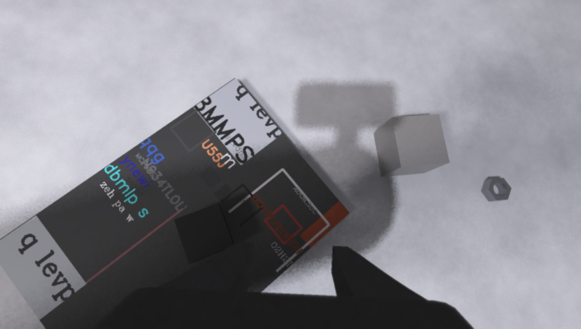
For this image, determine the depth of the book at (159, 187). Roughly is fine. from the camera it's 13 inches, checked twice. It's 13 inches, as stated.
